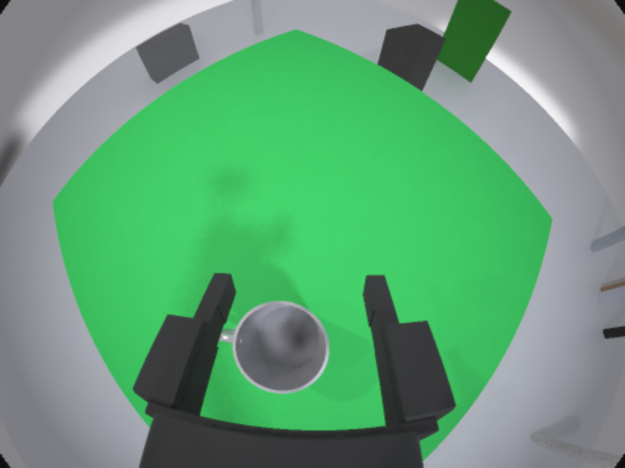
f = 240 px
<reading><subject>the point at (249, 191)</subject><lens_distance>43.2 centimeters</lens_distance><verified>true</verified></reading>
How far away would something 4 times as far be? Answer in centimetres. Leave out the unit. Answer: 172.8
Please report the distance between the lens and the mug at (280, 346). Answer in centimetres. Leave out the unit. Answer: 34.2
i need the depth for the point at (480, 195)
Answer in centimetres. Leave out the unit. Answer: 45.6
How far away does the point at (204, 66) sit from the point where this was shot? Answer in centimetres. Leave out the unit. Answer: 203.8
